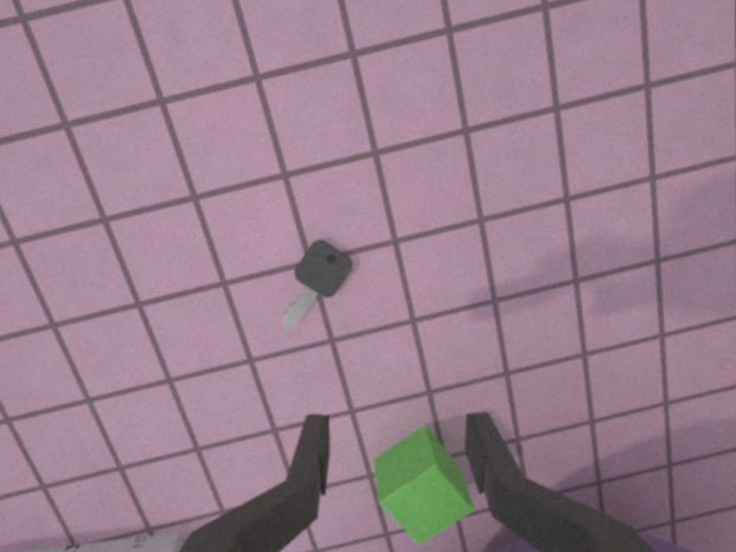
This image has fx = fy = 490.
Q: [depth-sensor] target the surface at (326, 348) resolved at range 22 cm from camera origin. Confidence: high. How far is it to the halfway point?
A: 11 cm
